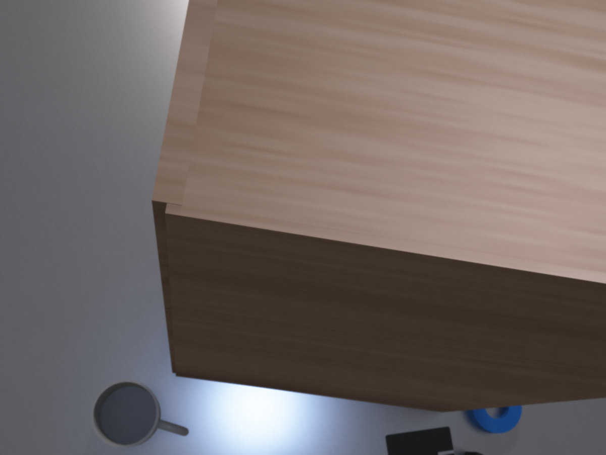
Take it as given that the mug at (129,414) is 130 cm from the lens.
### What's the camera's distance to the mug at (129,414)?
130 cm

